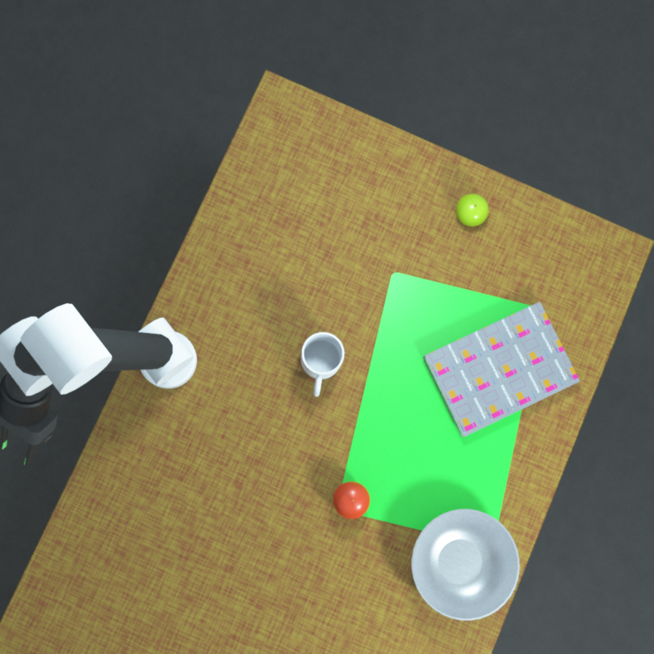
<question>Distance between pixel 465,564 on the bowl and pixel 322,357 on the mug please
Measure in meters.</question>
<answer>0.45 meters</answer>
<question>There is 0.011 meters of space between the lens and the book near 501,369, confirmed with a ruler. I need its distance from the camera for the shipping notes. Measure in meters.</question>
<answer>About 1.83 meters, going by the photo. Is 0.011 meters a typo?</answer>
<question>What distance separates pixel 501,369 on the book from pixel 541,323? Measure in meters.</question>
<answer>0.11 meters</answer>
